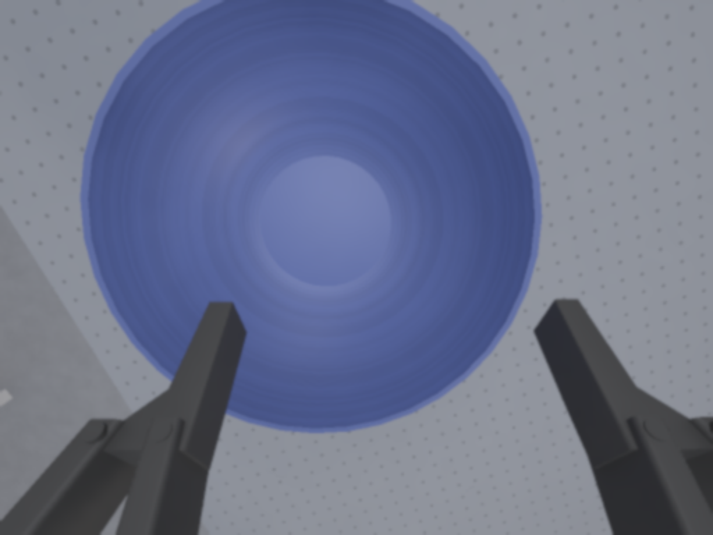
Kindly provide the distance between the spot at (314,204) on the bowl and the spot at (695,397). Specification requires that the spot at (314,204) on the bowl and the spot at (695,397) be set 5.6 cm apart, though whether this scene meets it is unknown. 31 cm
